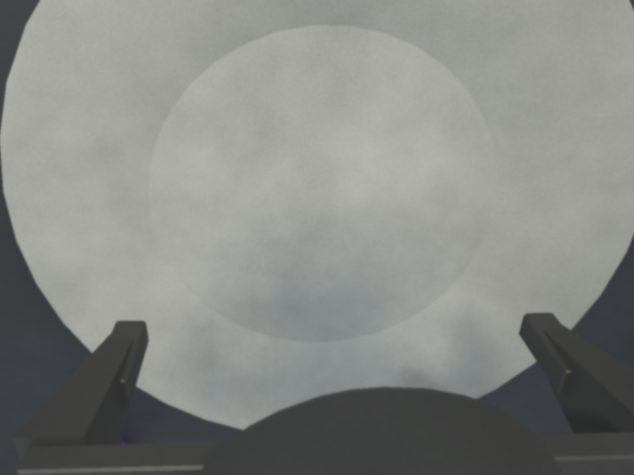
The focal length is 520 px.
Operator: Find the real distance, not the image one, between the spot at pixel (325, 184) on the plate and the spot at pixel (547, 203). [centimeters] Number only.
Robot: 9
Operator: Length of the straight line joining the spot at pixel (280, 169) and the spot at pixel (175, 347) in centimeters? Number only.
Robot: 10.1
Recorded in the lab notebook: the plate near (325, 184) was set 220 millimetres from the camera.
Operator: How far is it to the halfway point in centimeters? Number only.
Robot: 11
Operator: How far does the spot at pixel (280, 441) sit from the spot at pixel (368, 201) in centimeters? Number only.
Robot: 15.7
